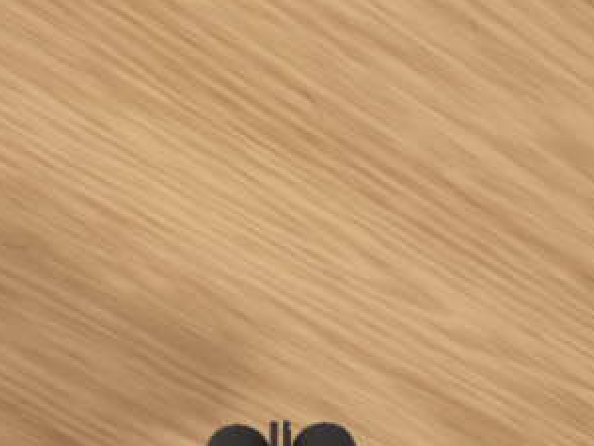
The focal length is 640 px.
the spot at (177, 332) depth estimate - 15.3 cm
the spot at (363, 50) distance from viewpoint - 16.5 cm
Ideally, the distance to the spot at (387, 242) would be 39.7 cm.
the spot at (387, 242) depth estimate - 16.2 cm
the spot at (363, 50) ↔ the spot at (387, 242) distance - 4.8 cm
